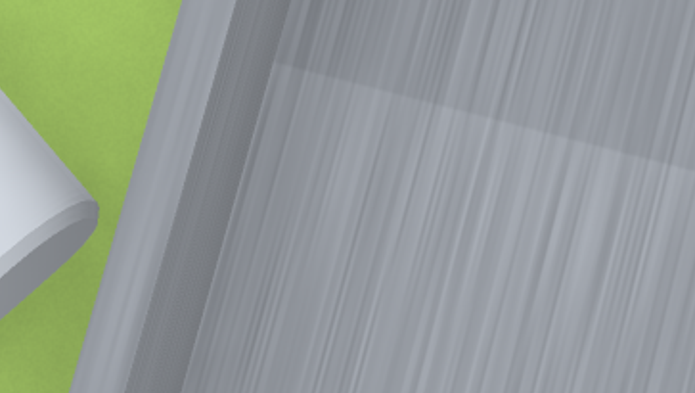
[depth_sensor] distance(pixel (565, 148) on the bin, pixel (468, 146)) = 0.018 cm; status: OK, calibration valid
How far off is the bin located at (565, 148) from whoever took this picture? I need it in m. Approx. 0.238 metres
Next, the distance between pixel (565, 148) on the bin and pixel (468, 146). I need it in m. Roughly 0.018 metres. The 0.018 cm figure must have the wrong number or unit.
